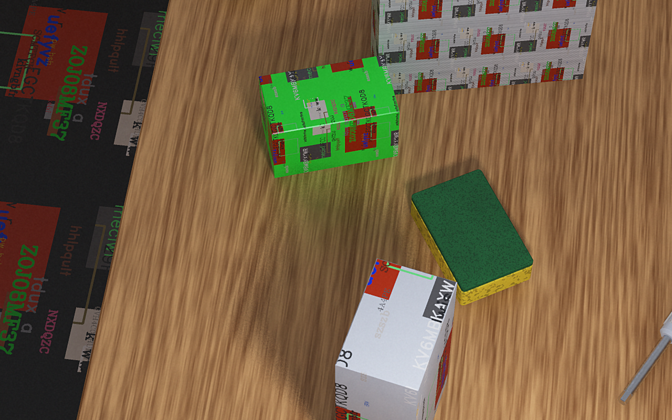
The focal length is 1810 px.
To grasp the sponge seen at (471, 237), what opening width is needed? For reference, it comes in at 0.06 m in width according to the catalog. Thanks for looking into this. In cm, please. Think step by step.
True size ≈ 6.0 cm, as given
So the width is 6.0 cm.
